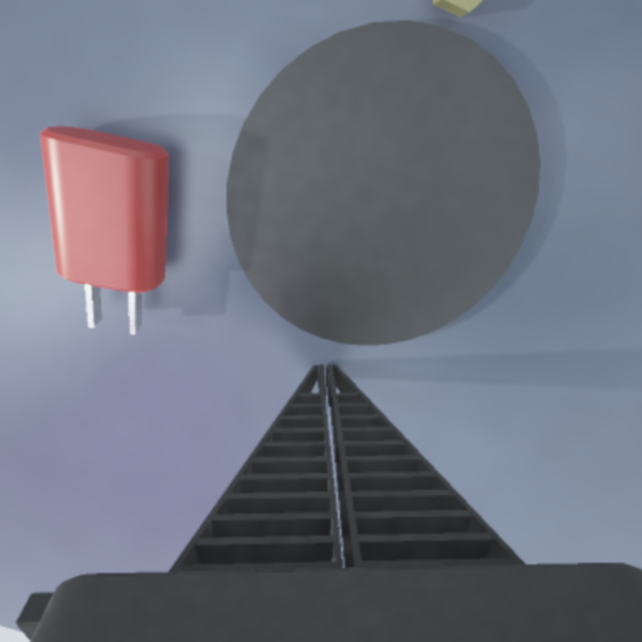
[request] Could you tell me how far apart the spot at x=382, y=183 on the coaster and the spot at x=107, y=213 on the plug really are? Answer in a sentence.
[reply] I get 2.9 in.
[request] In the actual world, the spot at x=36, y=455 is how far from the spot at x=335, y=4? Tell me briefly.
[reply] About 7.8 in apart.
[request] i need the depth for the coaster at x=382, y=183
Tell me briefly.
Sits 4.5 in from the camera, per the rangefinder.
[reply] Depth: 4.5 in.
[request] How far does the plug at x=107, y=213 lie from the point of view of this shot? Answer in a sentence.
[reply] That's 3.9 in.
